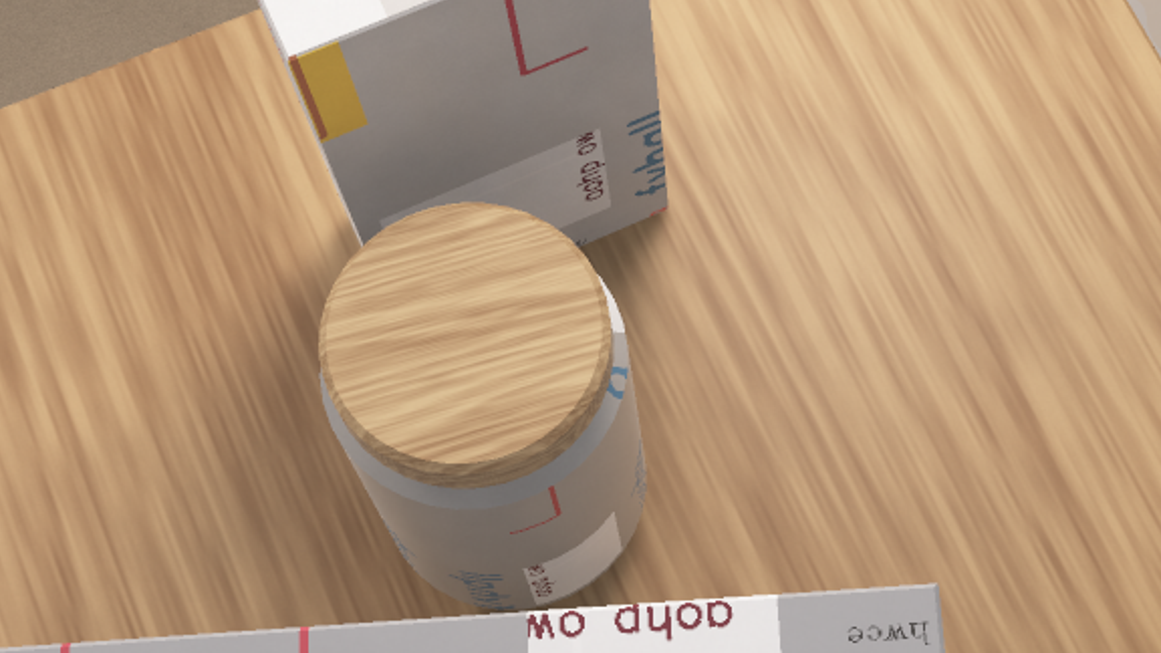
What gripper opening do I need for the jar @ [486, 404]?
approx. 71 millimetres
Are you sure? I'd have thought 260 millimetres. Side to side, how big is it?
approx. 71 millimetres
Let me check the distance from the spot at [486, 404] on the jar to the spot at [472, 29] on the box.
approx. 88 millimetres
